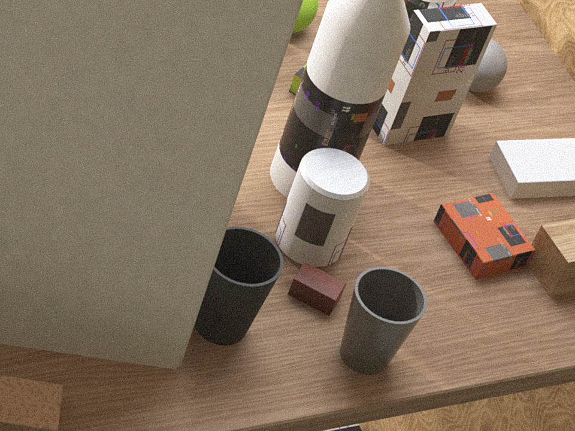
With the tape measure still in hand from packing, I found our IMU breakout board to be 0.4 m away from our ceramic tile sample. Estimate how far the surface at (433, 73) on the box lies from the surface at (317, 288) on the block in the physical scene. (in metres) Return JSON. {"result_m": 0.31}
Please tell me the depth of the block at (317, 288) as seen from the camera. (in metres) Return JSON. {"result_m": 1.77}
